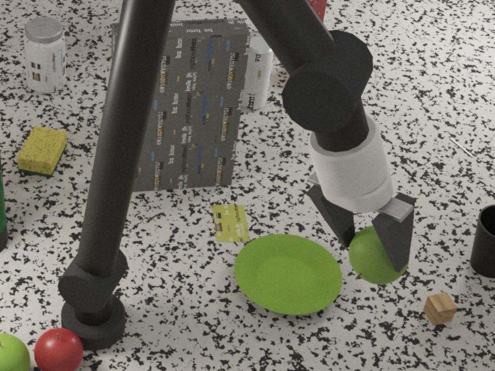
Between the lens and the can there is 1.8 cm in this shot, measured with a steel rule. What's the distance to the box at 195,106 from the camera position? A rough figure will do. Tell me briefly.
1.5 m from the camera.
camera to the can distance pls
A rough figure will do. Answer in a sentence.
It looks closer to 1.8 m, so I'd double-check that 1.8 cm.
